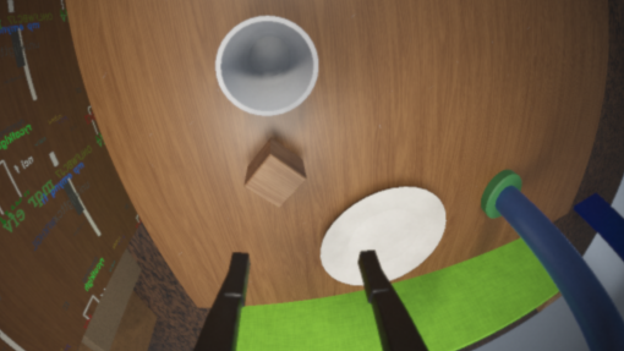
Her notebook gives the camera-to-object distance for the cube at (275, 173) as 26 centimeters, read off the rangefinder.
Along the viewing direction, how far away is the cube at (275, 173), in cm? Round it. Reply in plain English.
The cube at (275, 173) is at a depth of 26 centimeters.
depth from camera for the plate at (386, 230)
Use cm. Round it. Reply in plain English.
The distance between the lens and the plate at (386, 230) is 38 centimeters.
